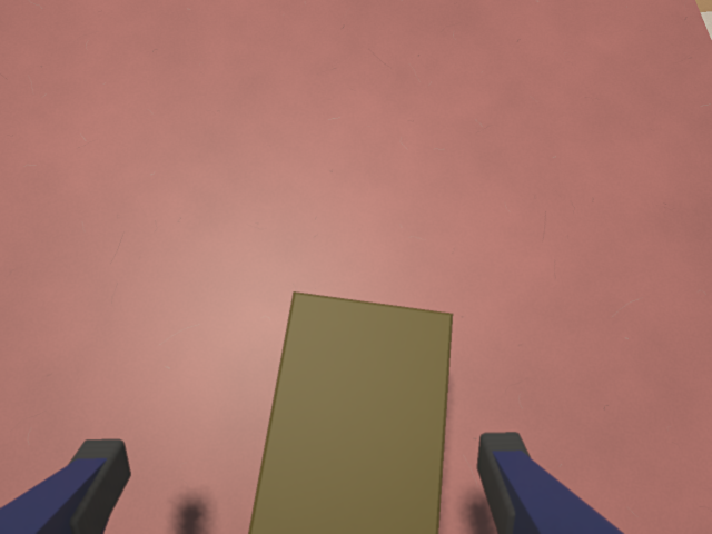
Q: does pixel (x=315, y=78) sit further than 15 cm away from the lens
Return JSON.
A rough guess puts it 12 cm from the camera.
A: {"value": true}
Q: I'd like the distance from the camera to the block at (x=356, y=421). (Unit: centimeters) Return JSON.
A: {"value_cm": 12.2}
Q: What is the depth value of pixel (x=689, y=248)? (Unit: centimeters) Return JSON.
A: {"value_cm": 18.9}
